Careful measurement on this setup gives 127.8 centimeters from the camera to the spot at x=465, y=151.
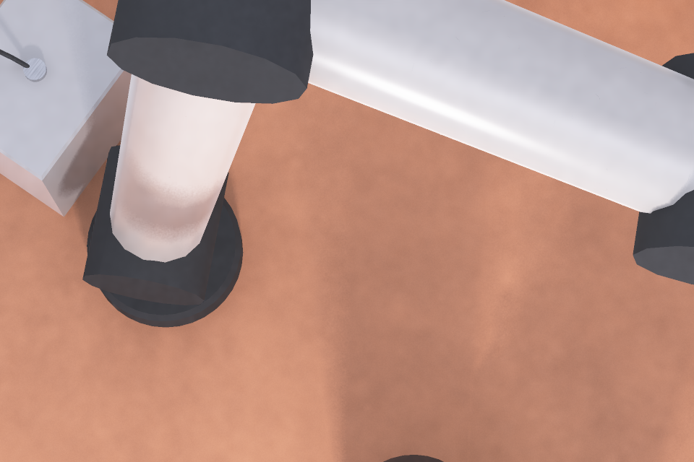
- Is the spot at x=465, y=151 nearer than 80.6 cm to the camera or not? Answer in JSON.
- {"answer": false}
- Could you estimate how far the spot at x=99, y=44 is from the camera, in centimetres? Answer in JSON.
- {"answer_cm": 119.2}
